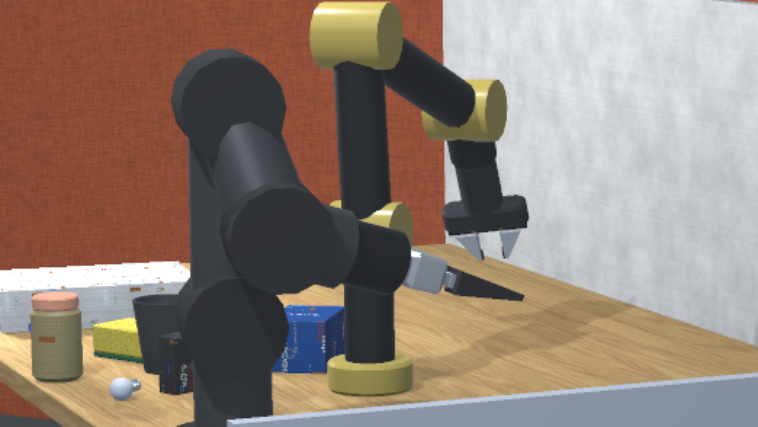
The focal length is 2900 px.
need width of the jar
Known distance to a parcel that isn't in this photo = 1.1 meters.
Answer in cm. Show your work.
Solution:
Depth ≈ 341.5 cm
Edge pixels: (31, 337), (82, 337)
Span in the image = 82 - 31 = 51 px
True span = depth * span in the image / focal length = 341.5 * 51 / 2900 = 6.0 cm
